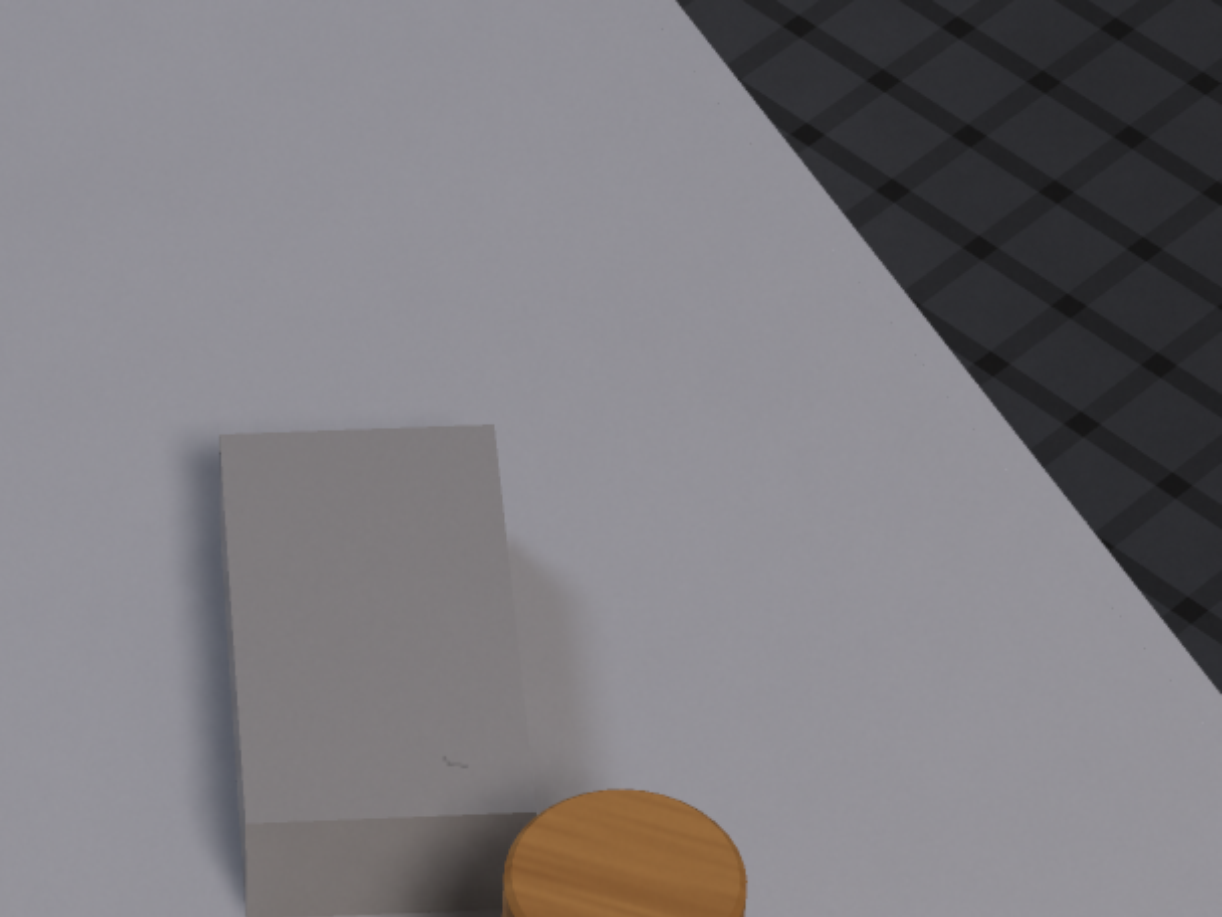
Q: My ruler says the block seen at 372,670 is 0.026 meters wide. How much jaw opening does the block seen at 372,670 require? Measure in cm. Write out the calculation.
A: Actual span = 2.6 cm, as given
There's nothing to calculate: the width is 2.6 cm.
